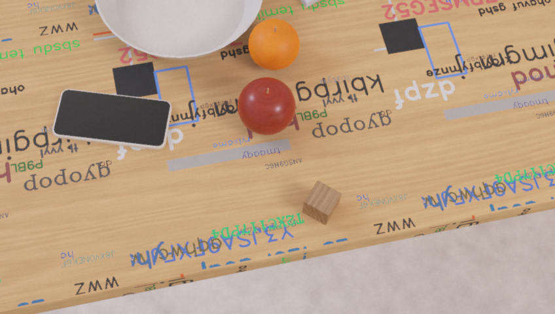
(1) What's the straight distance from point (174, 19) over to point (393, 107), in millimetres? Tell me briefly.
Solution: That's roughly 339 mm.
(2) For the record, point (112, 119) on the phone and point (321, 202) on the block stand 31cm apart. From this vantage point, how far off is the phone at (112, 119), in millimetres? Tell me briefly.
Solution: Depth: 1225 mm.
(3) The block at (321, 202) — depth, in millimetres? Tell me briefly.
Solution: 1157 mm from the camera.
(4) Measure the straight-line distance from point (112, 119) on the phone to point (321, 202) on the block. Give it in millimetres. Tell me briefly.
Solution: It comes to 310 mm.
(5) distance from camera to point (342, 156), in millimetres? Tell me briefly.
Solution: 1228 mm from the camera.
